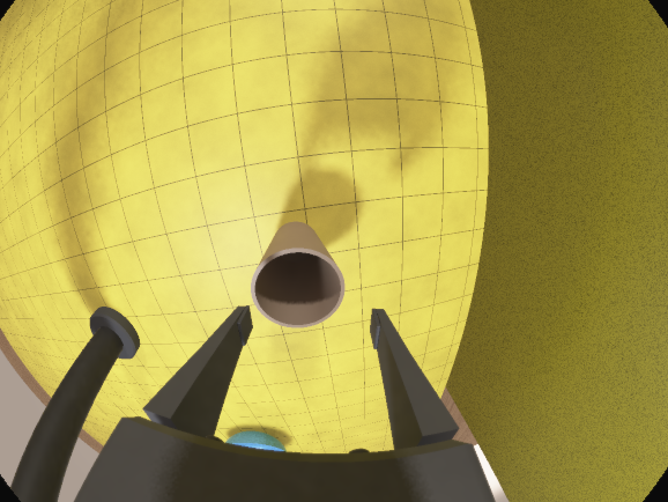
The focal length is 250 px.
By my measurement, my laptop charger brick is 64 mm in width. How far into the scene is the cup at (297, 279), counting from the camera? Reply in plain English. In camera coordinates, the cup at (297, 279) has a depth of 235 mm.
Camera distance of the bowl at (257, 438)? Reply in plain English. The camera sees the bowl at (257, 438) at a depth of 359 mm.
